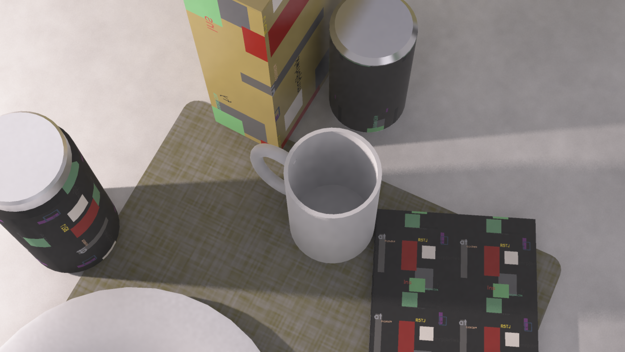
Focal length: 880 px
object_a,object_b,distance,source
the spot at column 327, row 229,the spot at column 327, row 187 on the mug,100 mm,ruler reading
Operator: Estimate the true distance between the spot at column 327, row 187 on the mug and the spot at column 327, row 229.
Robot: That's given as 100 mm.
